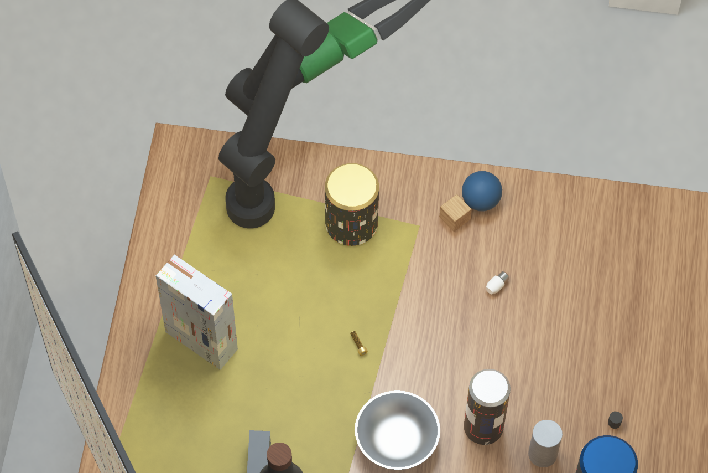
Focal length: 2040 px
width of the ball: 6 centimeters.
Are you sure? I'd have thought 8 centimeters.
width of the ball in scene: 6 centimeters.
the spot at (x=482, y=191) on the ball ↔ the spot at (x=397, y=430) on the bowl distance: 36 centimeters.
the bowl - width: 11 centimeters.
